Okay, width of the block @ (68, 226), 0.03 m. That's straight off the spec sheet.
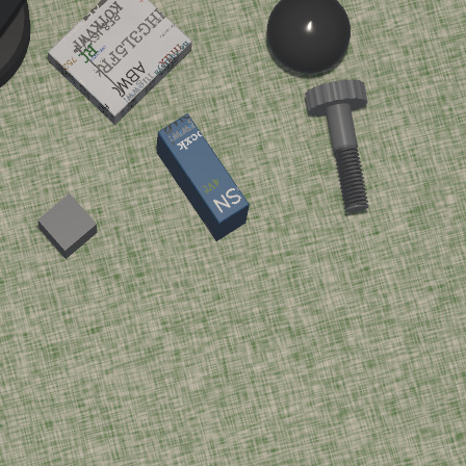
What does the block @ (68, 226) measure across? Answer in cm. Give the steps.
Actual span = 3.0 cm (your figure)
No estimate is needed, so the answer is 3.0 cm.
